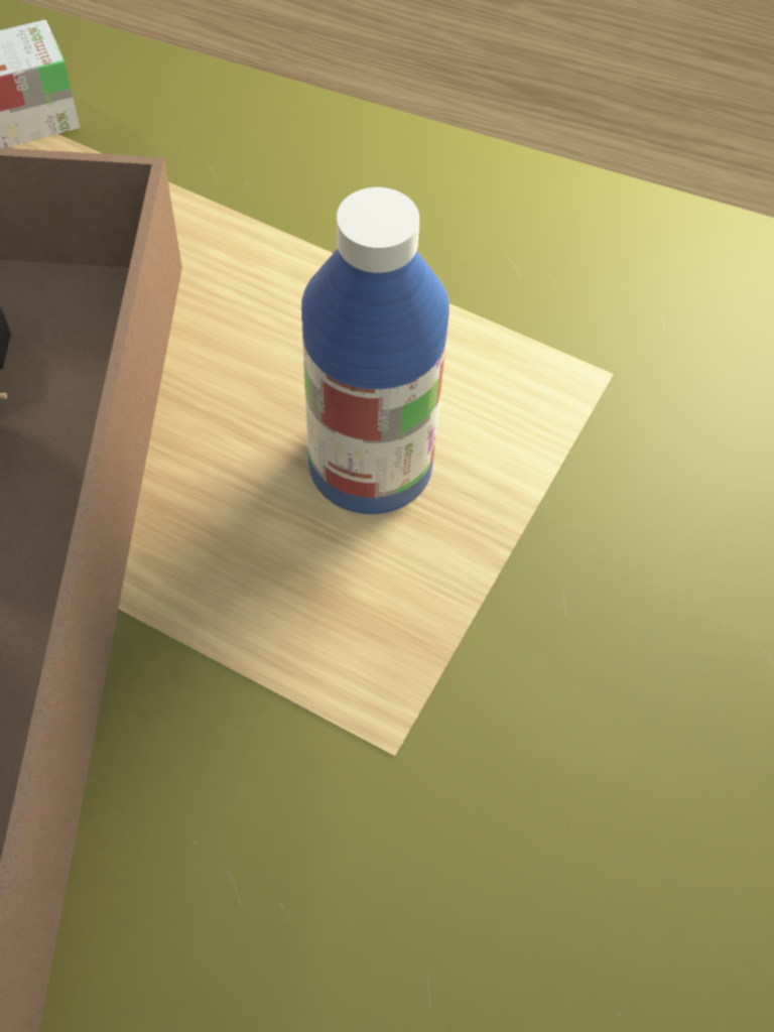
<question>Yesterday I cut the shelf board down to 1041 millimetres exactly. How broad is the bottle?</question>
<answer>Roughly 57 millimetres</answer>
